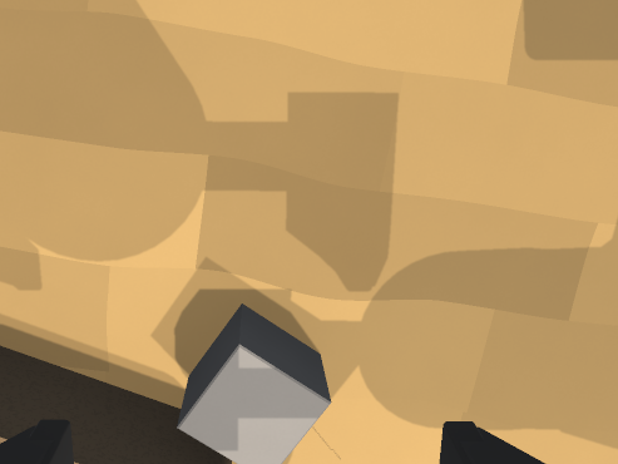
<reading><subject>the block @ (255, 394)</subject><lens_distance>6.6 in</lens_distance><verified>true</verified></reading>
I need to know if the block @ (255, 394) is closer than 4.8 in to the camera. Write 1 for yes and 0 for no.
0
